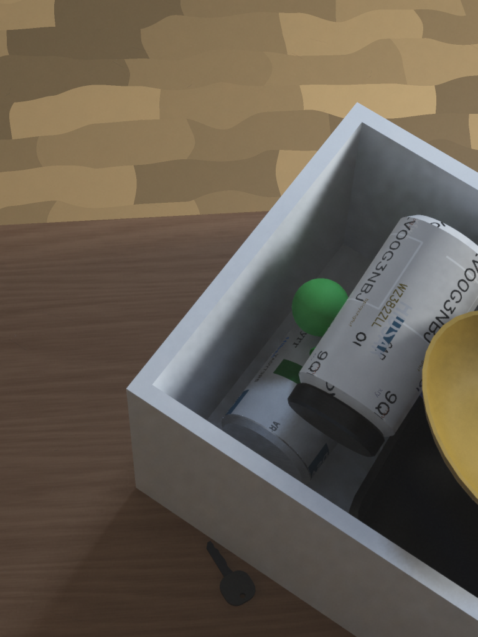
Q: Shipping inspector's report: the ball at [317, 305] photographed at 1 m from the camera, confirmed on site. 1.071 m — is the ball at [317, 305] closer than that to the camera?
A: Yep.
